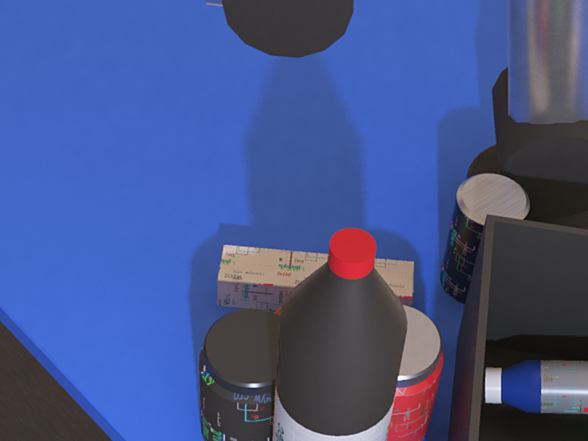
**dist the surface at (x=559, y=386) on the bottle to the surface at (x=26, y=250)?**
20.3 inches

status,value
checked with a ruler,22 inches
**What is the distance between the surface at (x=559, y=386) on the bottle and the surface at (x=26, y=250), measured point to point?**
22 inches

